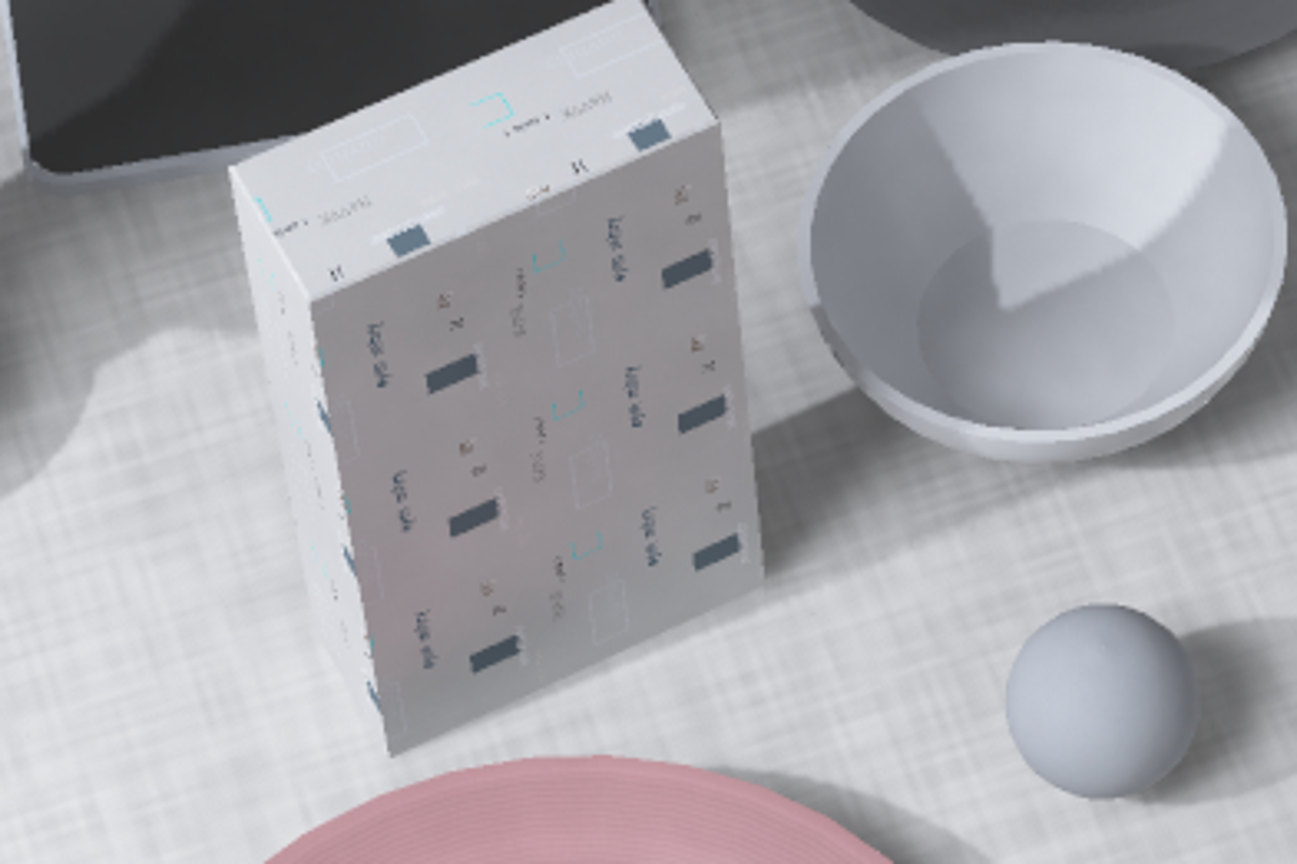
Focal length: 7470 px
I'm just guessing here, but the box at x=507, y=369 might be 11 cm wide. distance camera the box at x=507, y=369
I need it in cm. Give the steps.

Physical span: about 10.6 cm
Edges: (287, 472), (733, 279)
Span in pixels = sqrt((733 - 287)^2 + (472 - 279)^2) = 486 px
Distance from the camera = focal length * physical span / span in pixels = 7470 * 10.6 / 486 = 162.9 cm
